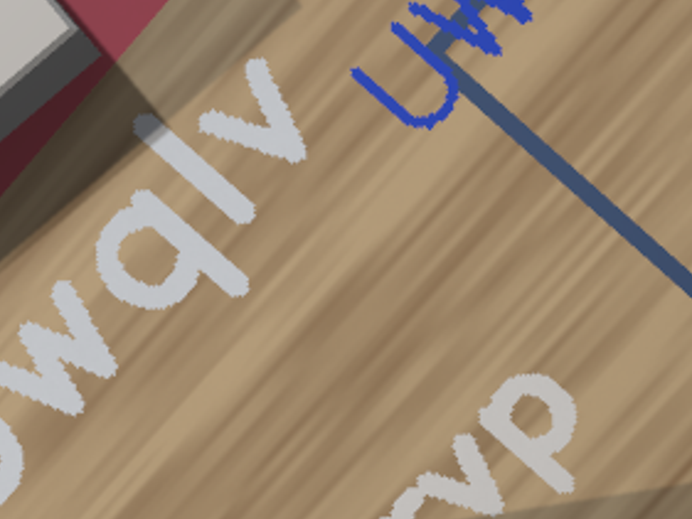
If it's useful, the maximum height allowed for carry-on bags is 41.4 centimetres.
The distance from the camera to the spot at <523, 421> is 17.7 centimetres.
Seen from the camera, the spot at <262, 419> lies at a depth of 17.4 centimetres.
